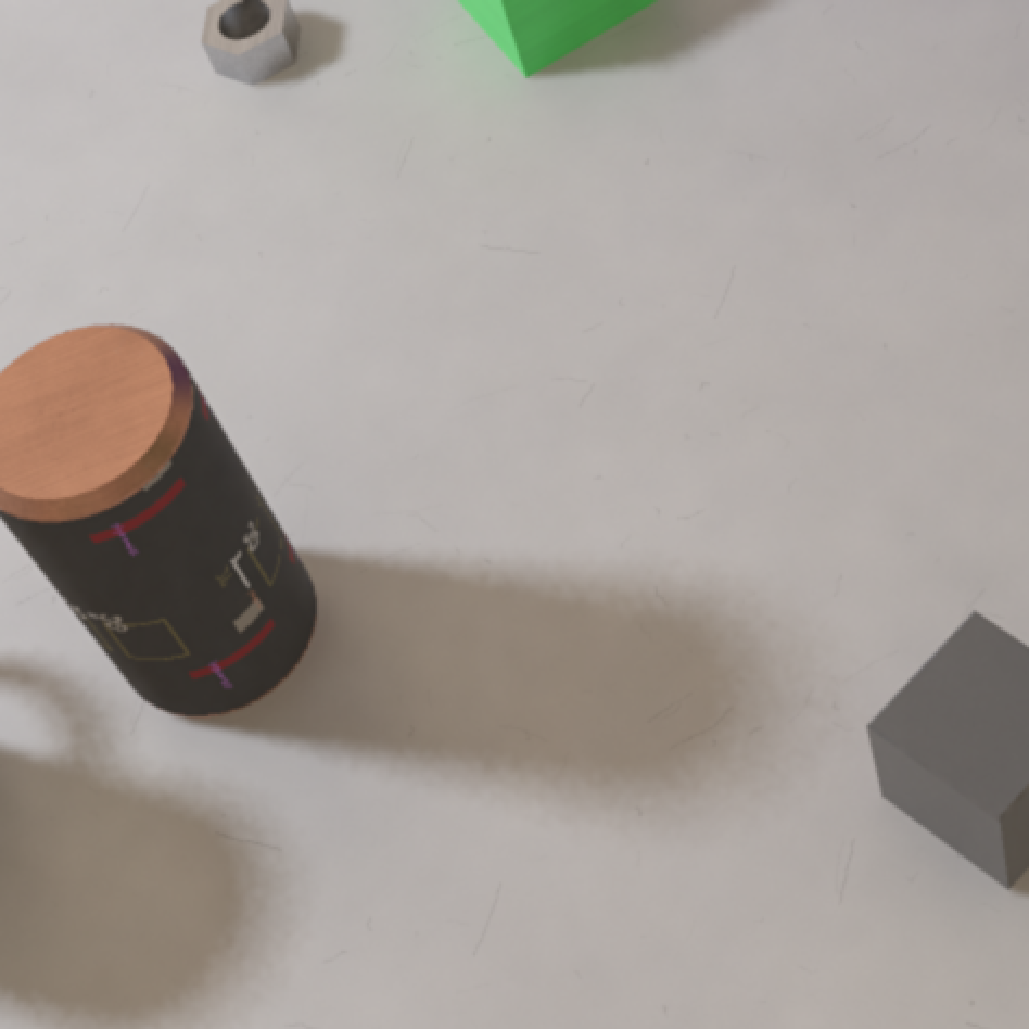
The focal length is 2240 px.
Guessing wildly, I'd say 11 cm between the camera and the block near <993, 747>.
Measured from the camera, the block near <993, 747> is 58.5 cm away.
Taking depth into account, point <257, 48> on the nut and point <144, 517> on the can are 28.7 cm apart.
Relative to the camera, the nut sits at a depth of 83.5 cm.
